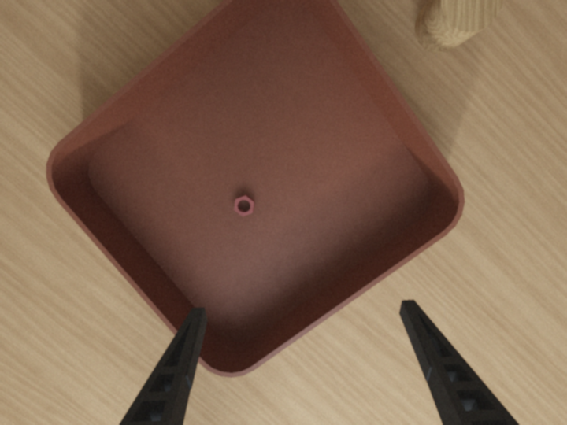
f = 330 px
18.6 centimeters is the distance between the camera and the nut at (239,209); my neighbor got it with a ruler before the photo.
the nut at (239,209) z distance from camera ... 18.6 centimeters
